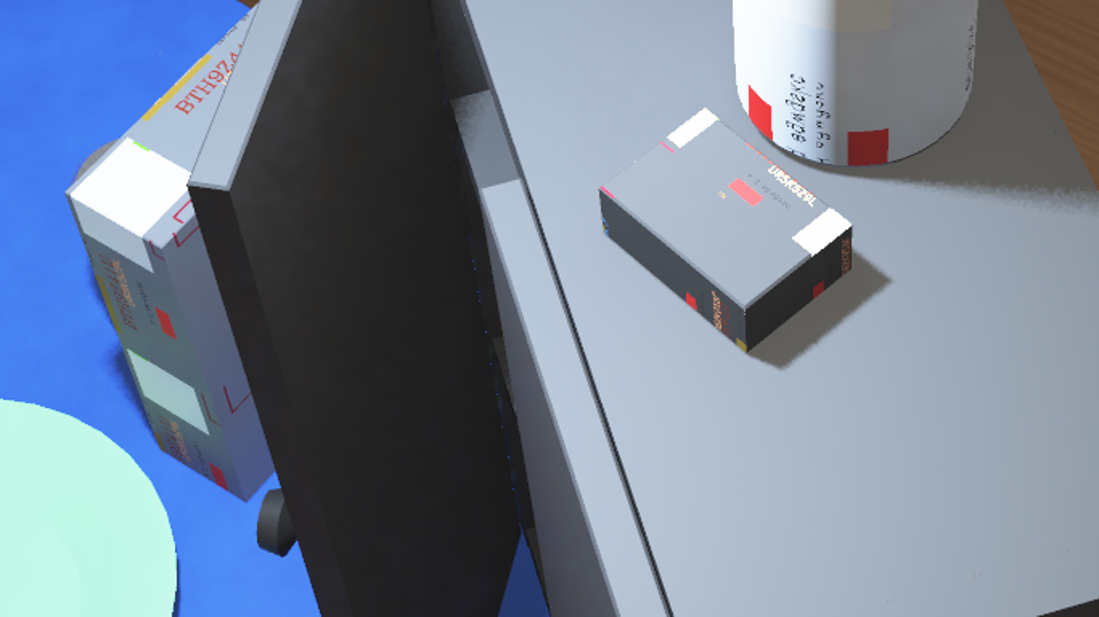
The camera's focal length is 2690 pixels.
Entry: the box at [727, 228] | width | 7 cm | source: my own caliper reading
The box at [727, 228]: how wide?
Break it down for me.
True size ≈ 7.0 cm (your figure)
No estimate is needed, so the answer is 7.0 cm.
